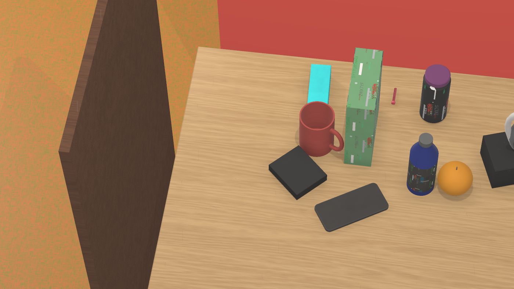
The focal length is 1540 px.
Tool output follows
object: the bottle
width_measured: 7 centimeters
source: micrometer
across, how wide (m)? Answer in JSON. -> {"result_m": 0.07}
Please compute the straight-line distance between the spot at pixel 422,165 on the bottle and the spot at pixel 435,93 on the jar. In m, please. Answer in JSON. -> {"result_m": 0.22}
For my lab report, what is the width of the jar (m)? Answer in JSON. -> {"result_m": 0.07}
